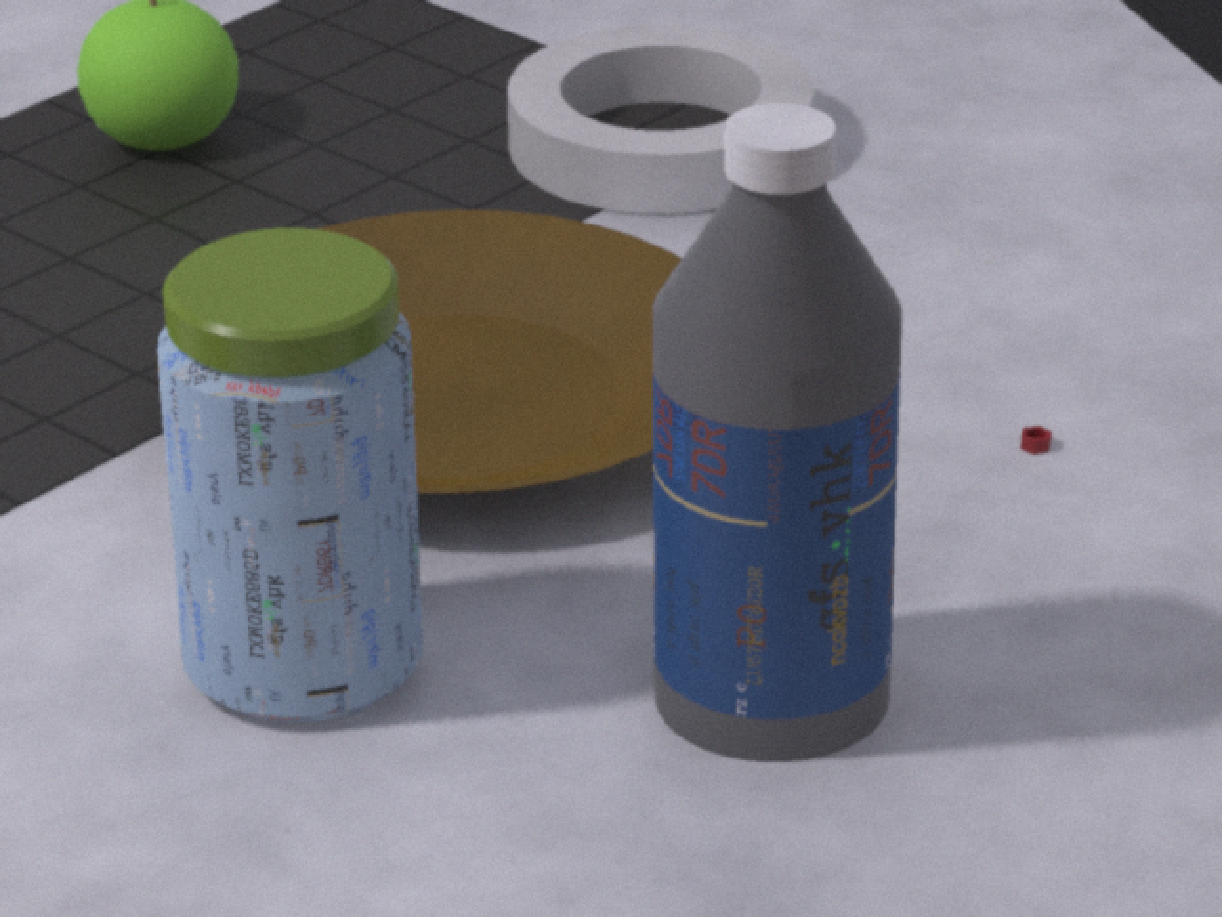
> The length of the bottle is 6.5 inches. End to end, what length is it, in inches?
Along its longest axis, the bottle measures 6.5 inches.
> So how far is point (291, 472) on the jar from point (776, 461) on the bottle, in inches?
The 3D distance between point (291, 472) on the jar and point (776, 461) on the bottle comes to 4.6 inches.
